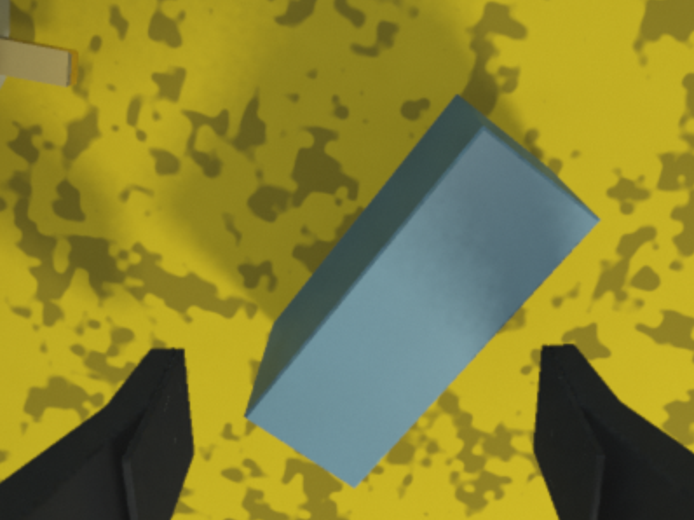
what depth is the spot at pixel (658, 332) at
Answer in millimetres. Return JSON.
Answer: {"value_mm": 161}
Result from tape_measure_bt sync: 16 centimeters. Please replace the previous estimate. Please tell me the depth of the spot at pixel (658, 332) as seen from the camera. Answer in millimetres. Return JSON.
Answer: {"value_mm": 160}
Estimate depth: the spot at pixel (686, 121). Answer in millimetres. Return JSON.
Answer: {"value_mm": 144}
